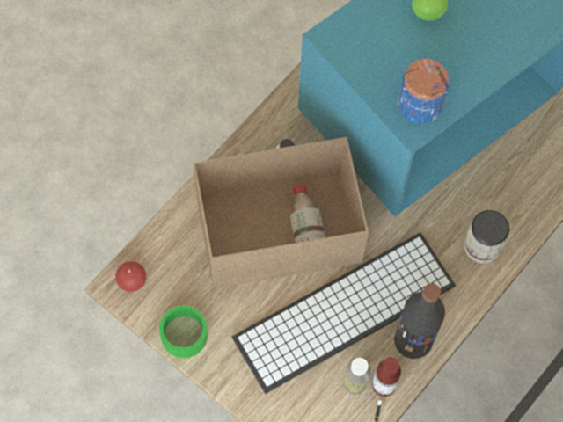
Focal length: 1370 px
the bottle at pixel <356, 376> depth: 2.53 m
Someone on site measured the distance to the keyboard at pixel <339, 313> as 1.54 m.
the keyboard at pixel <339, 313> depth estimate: 1.54 m
